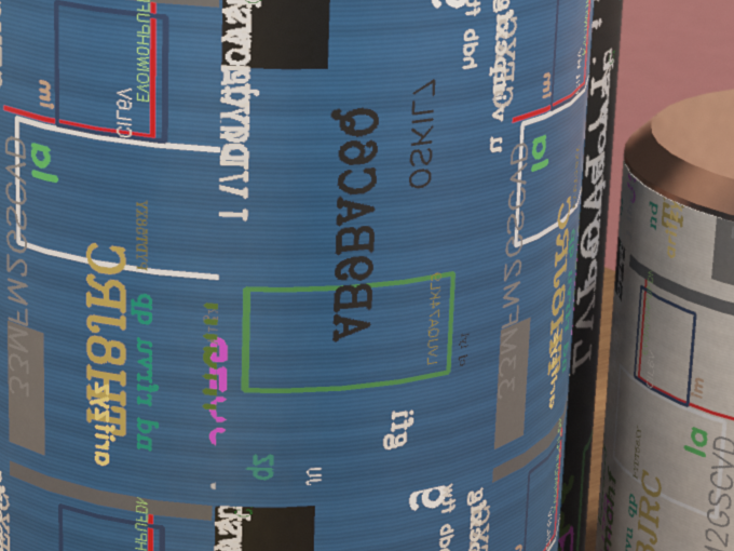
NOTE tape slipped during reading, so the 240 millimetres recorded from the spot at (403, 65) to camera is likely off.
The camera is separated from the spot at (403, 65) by 285 millimetres.
